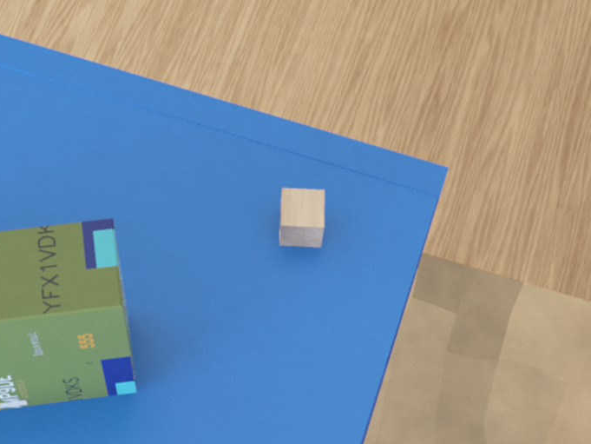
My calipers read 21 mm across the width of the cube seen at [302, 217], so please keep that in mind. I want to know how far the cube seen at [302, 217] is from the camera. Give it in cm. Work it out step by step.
True size ≈ 2.1 cm, as given
Endpoints: (281, 216), (324, 218)
Size in the image = √((324 − 281)² + (218 − 216)²) = 43 px
Focal length ≈ 1280 px
Distance from the camera = focal length × true size ÷ size in the image = 1280 × 2.1 ÷ 43 = 62.5 cm
